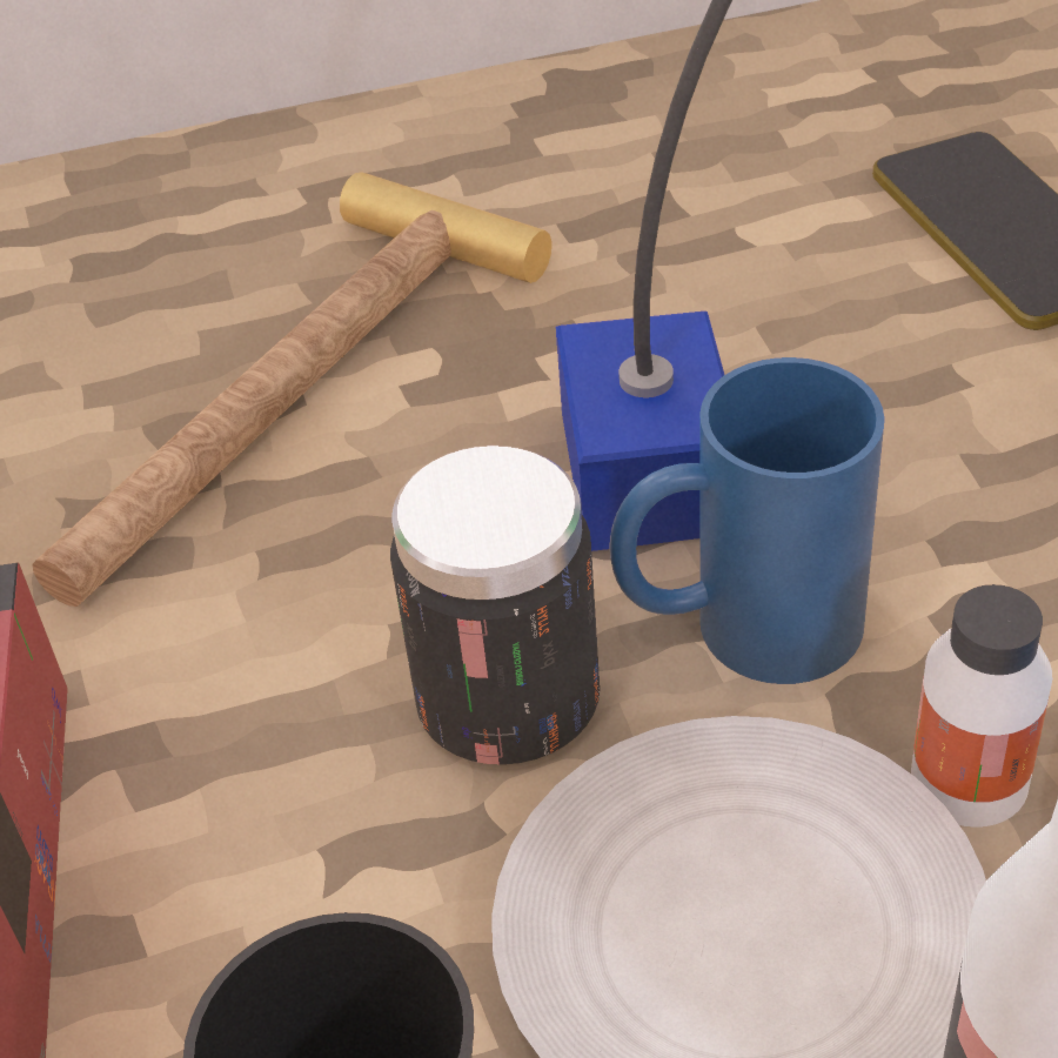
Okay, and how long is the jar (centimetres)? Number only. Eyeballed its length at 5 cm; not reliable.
11.8

